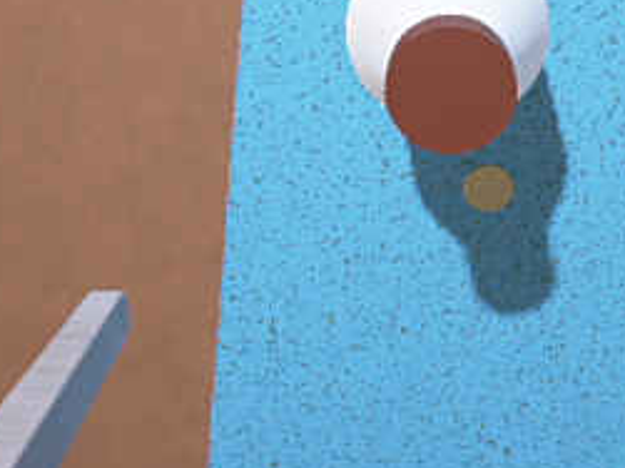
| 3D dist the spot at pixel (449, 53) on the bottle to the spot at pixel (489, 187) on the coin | 21 centimeters |
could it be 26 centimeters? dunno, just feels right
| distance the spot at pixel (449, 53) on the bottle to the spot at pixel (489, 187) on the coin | 21 centimeters |
